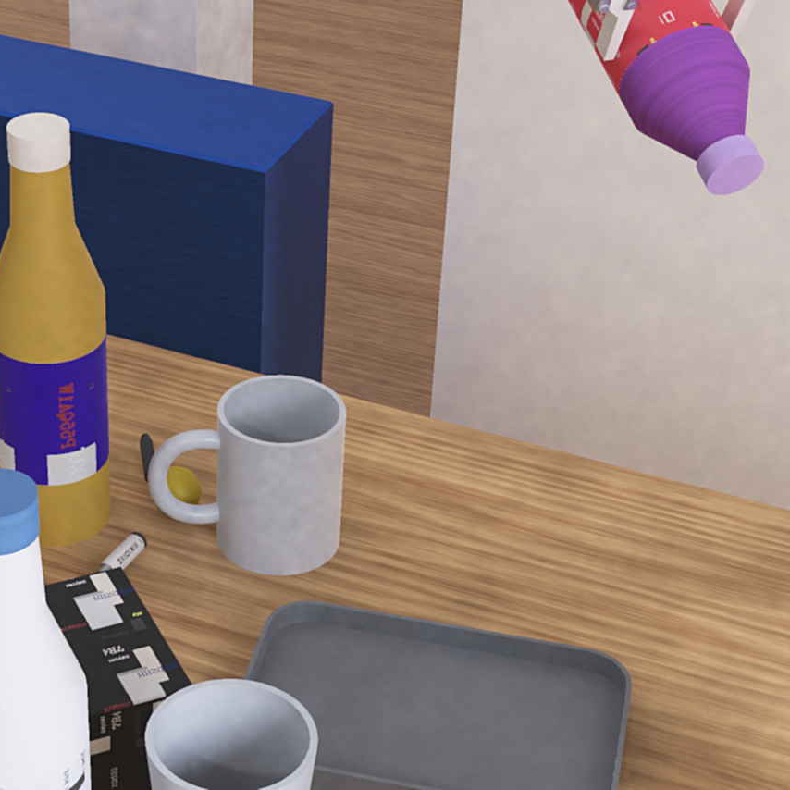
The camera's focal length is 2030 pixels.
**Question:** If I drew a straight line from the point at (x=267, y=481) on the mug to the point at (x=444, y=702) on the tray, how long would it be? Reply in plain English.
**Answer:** That's roughly 143 millimeters.

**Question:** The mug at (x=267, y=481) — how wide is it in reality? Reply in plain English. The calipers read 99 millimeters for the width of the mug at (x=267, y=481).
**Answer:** 99 millimeters wide.

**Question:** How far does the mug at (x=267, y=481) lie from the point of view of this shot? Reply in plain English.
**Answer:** It's 1027 millimeters away.

